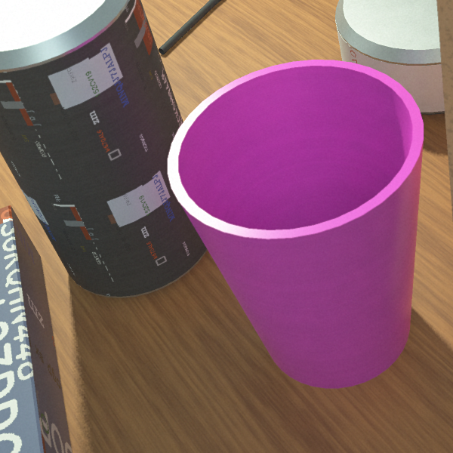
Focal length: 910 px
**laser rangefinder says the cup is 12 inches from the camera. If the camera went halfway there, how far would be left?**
6 inches

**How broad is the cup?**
2.7 inches

